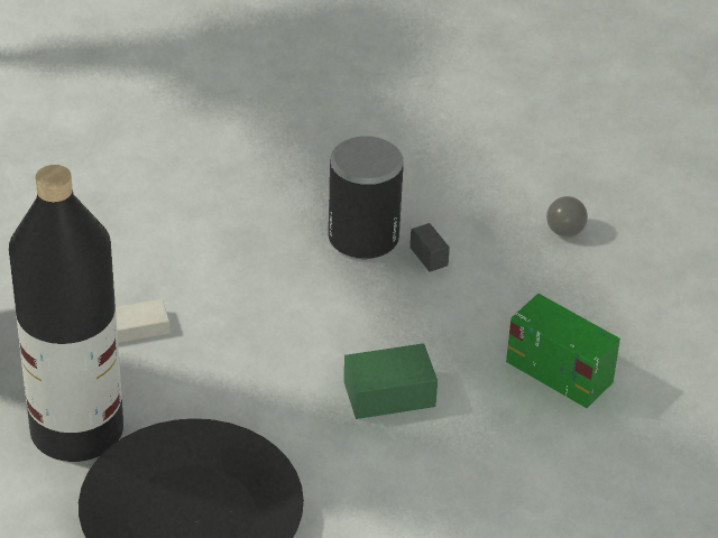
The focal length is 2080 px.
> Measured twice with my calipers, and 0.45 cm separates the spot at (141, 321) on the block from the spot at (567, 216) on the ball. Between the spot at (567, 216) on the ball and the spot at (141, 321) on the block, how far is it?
That 0.45 cm doesn't fit this picture. I'd estimate 0.45 m.
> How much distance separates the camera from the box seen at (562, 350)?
approximately 1.97 m
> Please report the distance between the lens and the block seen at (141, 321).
approximately 2.04 m
